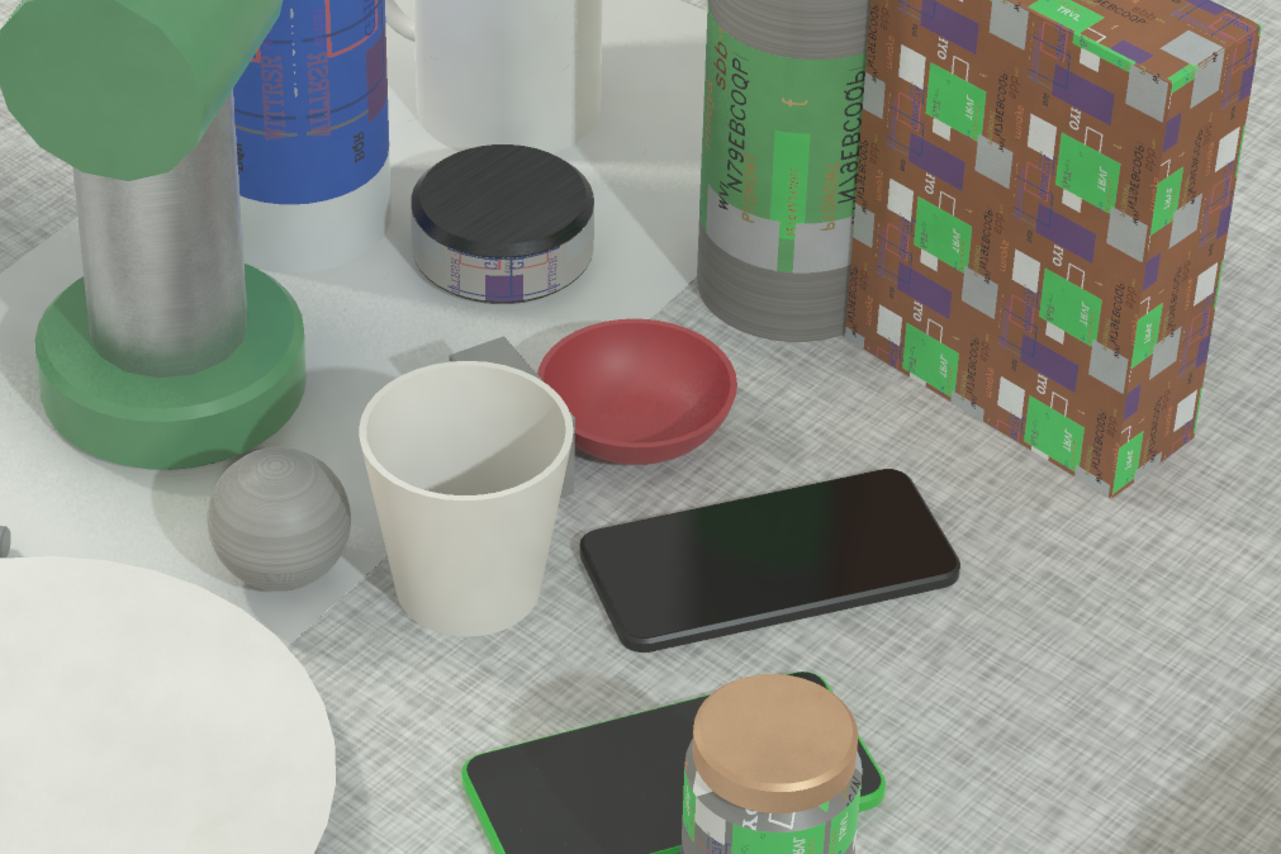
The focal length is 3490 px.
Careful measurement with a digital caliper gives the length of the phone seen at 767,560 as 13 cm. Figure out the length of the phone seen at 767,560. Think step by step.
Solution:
Real size = 13.0 cm (from the question)
There's nothing to calculate: the length is 13.0 cm.
